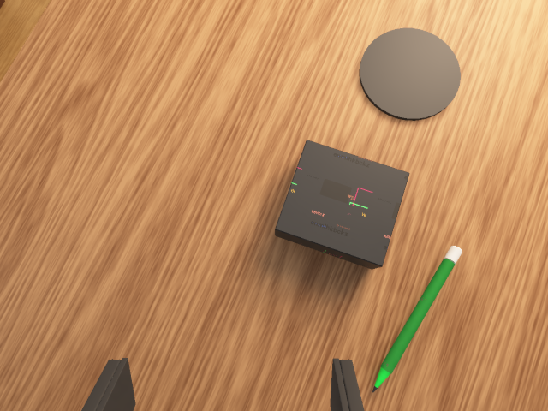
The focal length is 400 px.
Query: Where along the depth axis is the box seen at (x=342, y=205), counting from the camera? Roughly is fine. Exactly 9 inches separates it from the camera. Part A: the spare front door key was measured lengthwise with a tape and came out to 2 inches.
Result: From what you told me, 9 inches.
